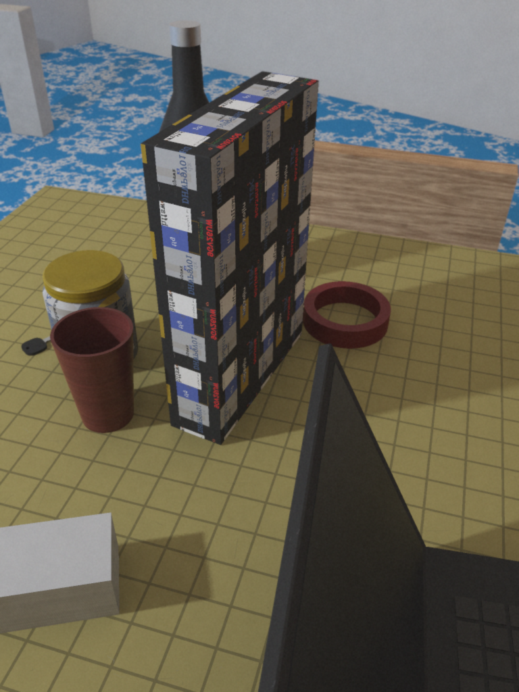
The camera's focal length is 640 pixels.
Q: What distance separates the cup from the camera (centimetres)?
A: 55.5
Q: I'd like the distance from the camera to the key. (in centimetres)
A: 70.7
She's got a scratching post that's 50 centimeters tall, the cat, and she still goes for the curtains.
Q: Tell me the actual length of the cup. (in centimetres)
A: 11.7
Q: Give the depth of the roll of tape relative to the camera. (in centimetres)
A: 70.2
